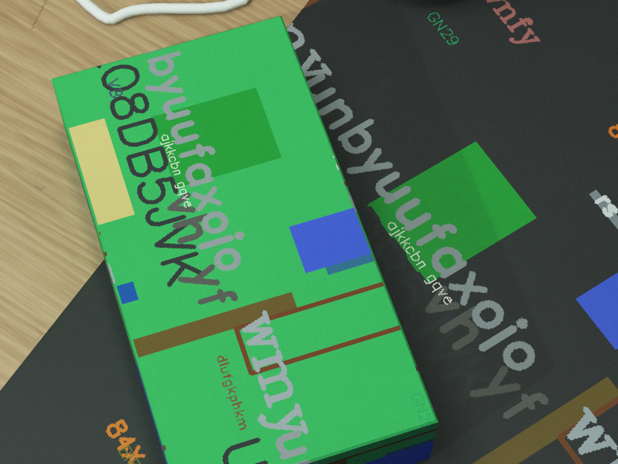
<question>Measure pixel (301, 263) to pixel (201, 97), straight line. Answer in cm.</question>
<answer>7.7 cm.</answer>
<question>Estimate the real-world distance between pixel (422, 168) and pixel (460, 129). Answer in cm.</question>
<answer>2.3 cm.</answer>
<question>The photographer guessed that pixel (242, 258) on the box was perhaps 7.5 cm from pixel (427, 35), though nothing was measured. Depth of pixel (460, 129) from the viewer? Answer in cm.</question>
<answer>61.9 cm.</answer>
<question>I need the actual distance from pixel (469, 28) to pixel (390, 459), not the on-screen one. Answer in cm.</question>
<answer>19.1 cm.</answer>
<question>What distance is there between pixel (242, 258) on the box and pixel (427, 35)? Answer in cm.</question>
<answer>14.5 cm.</answer>
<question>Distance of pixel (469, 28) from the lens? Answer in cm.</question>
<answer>64 cm.</answer>
